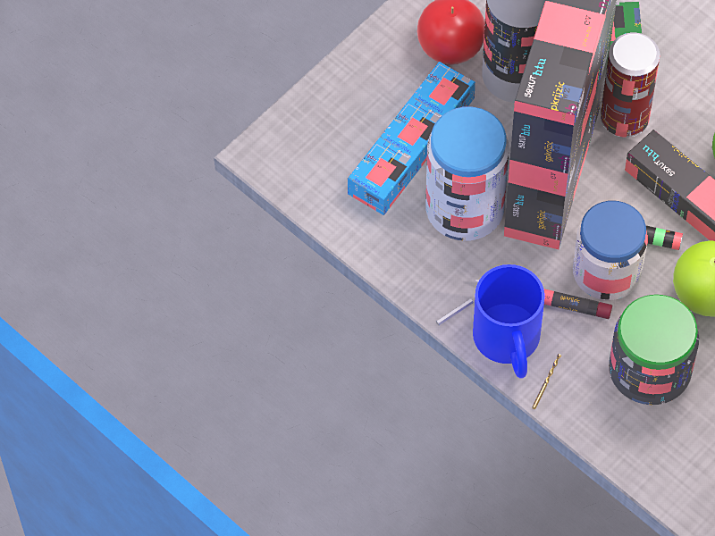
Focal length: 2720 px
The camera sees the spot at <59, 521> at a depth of 3.03 m.
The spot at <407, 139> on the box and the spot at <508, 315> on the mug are 0.22 m apart.
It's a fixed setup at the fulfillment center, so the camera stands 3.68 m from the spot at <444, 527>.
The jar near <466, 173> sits 2.75 m from the camera.
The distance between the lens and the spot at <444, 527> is 3.68 m.
